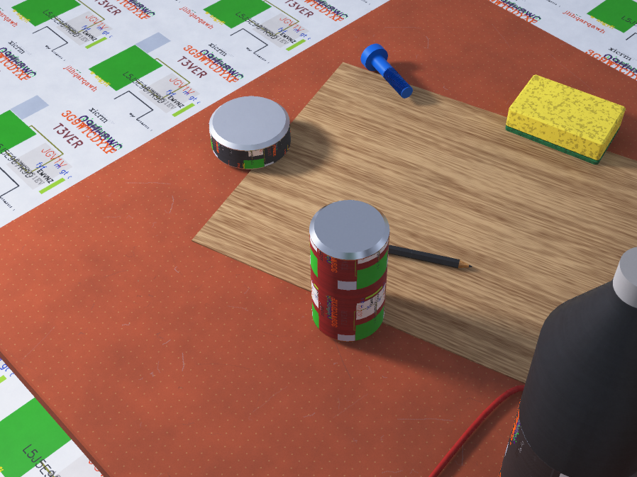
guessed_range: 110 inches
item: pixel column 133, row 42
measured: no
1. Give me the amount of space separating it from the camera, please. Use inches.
100.5 inches
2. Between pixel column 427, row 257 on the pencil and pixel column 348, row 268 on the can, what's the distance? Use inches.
6.2 inches
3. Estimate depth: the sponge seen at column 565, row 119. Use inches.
37.8 inches
